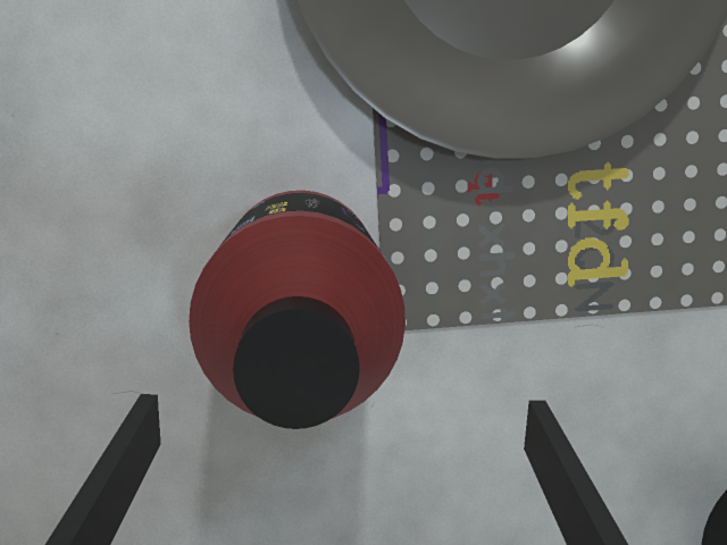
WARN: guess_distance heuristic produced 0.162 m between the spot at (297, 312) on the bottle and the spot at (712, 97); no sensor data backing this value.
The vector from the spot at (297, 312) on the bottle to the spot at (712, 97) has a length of 0.232 m.
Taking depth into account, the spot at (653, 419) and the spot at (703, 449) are 0.031 m apart.
